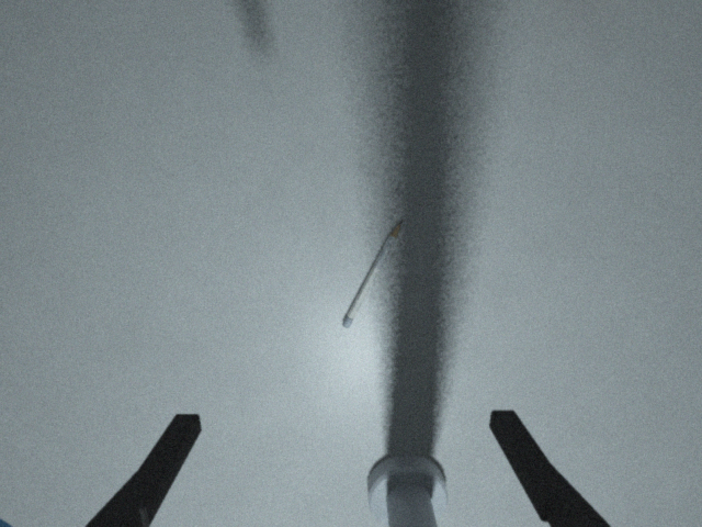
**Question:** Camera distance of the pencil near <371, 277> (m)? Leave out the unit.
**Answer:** 0.32

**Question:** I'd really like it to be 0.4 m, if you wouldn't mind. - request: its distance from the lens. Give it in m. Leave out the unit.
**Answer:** 0.32

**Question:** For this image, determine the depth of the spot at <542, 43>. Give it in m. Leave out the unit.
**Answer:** 0.28

